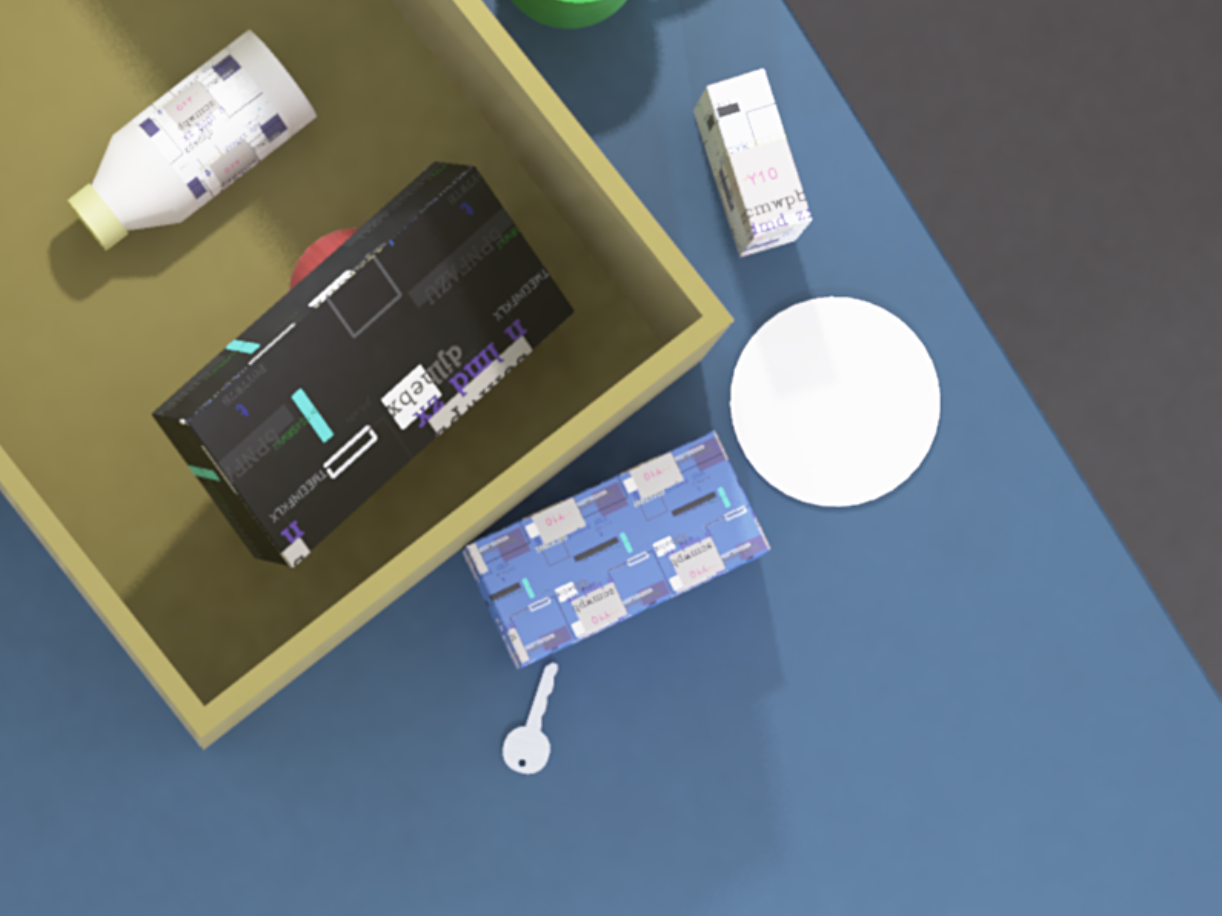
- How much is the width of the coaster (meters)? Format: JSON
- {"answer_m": 0.1}
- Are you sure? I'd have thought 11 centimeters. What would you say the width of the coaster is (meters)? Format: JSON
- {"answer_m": 0.1}
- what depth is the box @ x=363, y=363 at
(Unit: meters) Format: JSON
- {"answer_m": 3.11}
